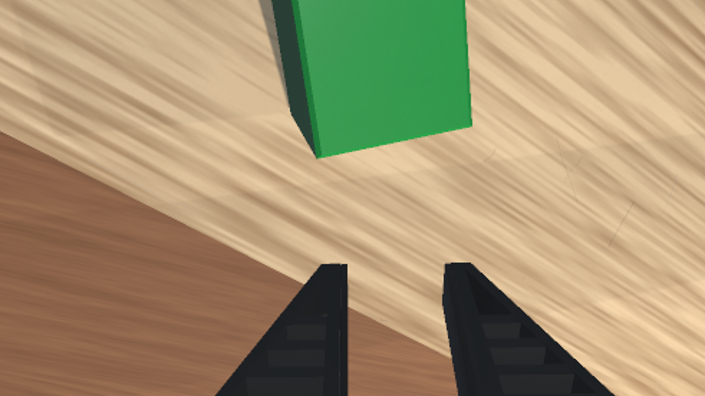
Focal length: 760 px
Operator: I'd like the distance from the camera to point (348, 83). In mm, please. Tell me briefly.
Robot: Around 181 millimeters.
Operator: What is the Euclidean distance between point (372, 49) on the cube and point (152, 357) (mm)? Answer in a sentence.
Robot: It comes to 130 millimeters.
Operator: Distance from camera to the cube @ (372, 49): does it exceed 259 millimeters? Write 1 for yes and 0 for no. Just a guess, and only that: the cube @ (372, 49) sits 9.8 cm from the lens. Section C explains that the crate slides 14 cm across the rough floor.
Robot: 0.
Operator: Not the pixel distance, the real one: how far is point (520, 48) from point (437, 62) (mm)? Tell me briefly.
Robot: Somewhere around 59 millimeters.
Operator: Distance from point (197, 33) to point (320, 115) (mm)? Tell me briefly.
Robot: Approximately 50 millimeters.
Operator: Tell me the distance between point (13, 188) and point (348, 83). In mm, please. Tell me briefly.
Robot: roughly 103 millimeters
